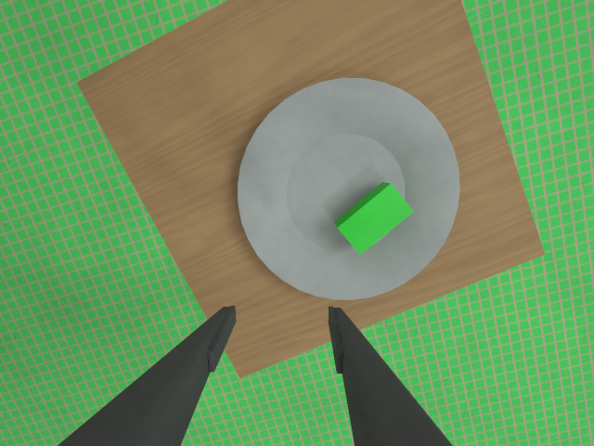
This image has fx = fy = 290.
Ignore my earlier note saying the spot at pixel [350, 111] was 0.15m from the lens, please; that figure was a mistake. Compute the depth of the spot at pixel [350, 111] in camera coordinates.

Around 0.2m

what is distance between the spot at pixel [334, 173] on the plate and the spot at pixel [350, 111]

Around 0.04m

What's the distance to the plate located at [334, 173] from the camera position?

Around 0.21m

